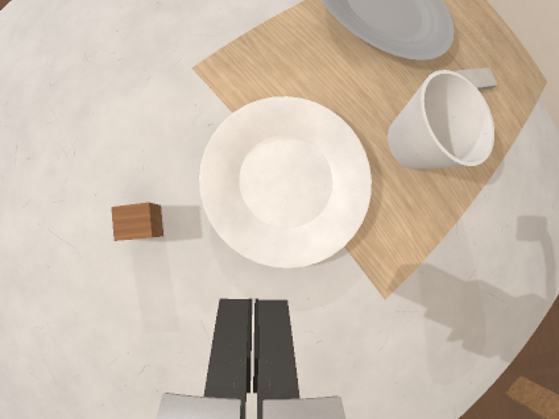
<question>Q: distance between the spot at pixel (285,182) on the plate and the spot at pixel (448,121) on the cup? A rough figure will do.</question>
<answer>6in.</answer>
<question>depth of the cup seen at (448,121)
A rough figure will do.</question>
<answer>9in.</answer>
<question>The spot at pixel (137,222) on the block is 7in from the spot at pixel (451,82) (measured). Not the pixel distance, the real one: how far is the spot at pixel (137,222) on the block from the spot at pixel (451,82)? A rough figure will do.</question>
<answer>7in.</answer>
